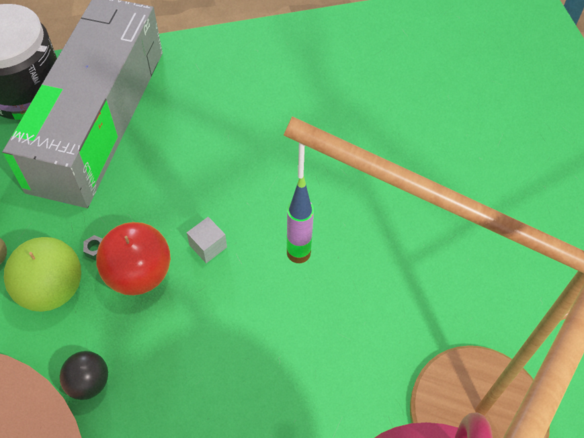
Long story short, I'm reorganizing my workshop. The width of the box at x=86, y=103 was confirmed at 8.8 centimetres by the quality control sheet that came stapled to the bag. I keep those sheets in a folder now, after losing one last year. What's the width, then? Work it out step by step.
Actual size = 8.8 cm (as stated)
There's nothing to calculate: the width is 8.8 cm.
